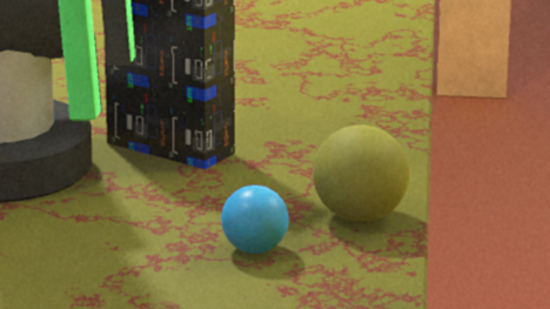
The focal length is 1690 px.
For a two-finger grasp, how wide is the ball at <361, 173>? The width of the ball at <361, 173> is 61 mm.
61 mm
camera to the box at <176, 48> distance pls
1178 mm
